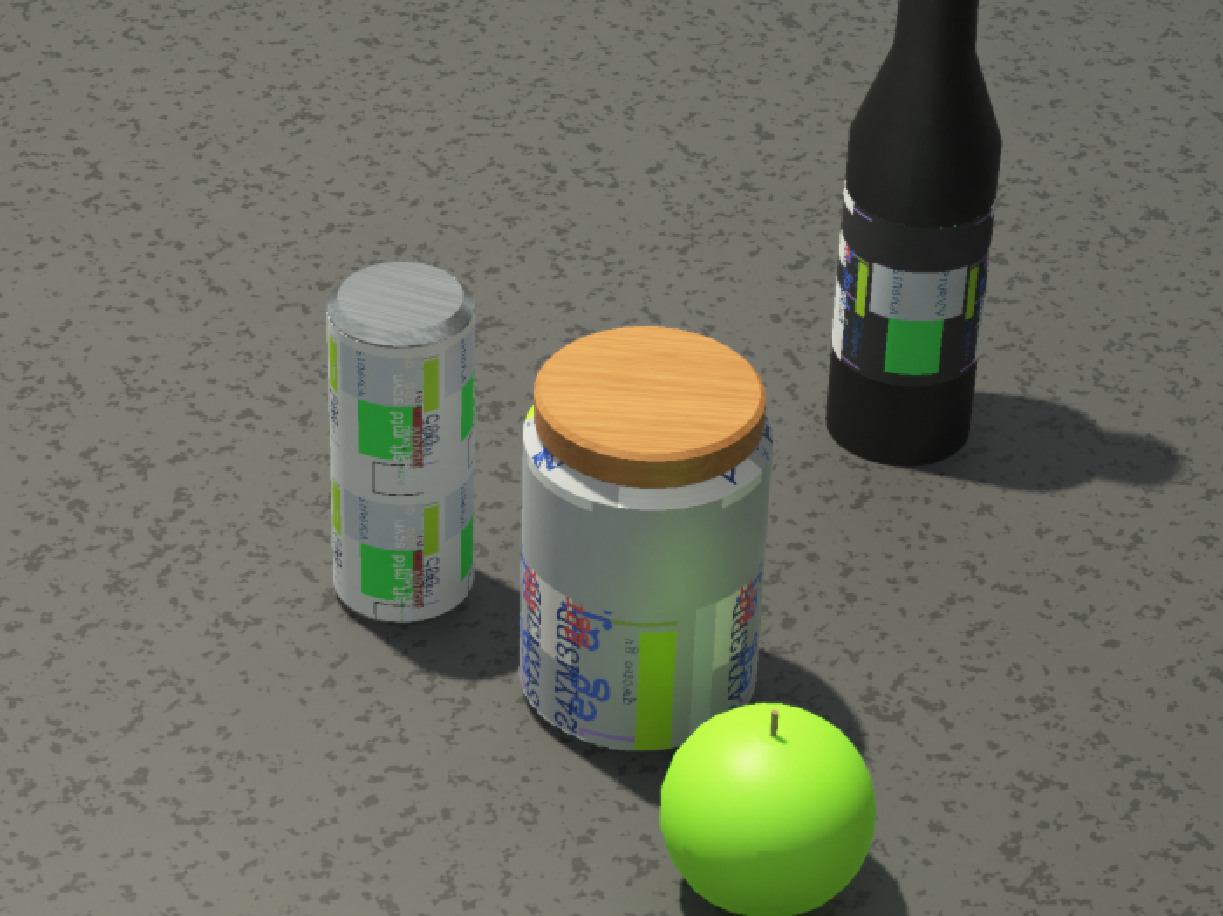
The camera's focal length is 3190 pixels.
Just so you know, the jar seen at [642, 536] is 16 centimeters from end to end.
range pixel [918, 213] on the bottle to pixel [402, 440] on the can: 23.8 centimeters
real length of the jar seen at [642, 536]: 16 centimeters
